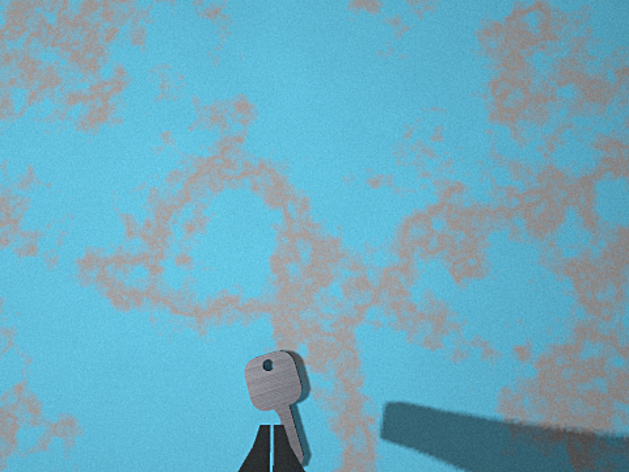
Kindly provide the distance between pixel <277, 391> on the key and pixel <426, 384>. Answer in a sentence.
They're about 5.1 cm apart.
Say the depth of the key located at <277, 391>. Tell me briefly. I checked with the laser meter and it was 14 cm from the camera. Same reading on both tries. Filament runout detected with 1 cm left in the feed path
14 cm.
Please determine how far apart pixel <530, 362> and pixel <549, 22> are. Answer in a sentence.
I get 11.7 cm.
